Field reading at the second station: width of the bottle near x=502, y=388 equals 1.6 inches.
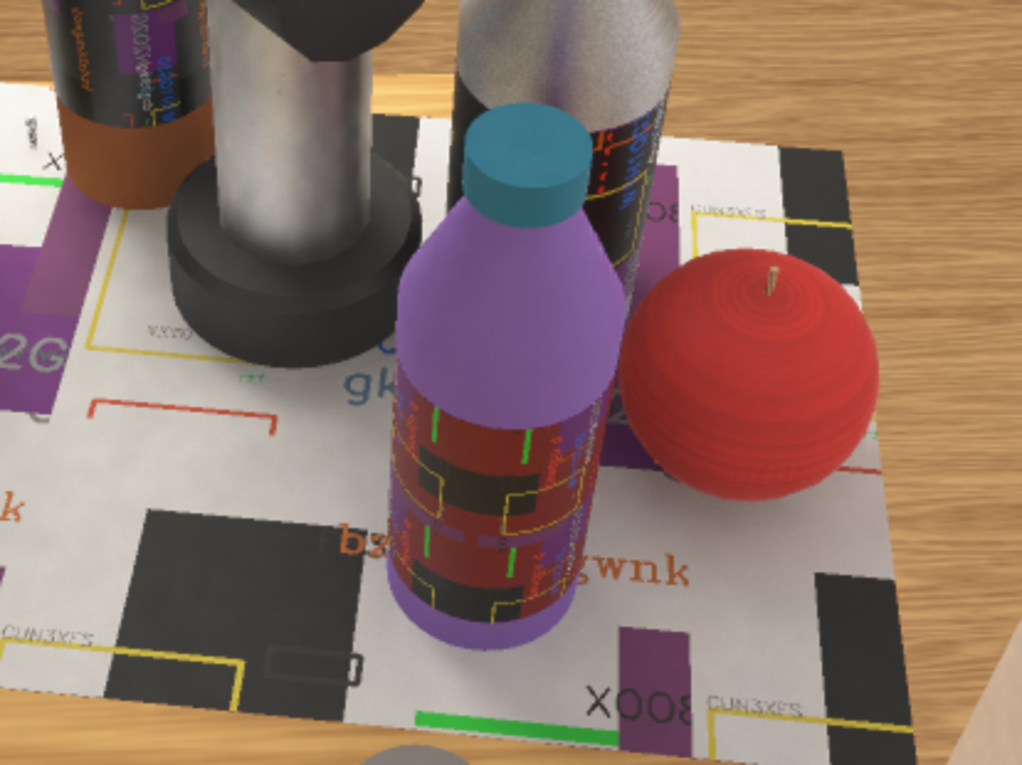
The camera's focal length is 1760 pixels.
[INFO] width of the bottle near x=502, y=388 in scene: 1.6 inches
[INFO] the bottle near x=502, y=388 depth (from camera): 12.4 inches
